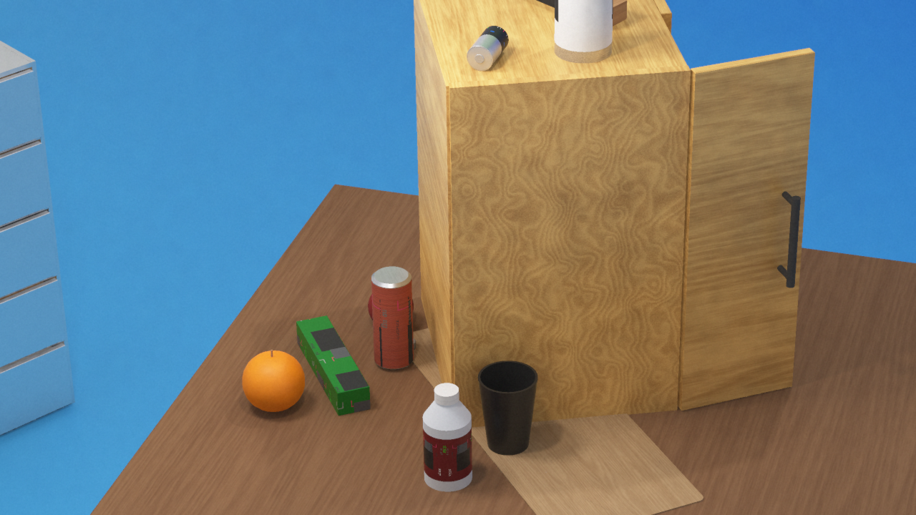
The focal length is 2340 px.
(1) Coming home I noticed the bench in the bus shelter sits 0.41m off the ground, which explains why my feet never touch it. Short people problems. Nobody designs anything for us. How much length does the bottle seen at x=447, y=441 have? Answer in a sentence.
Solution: I'd put the bottle seen at x=447, y=441 at 0.14m.
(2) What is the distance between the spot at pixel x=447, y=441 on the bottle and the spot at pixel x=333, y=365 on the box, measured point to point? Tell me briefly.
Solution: Straight line: 0.28m.
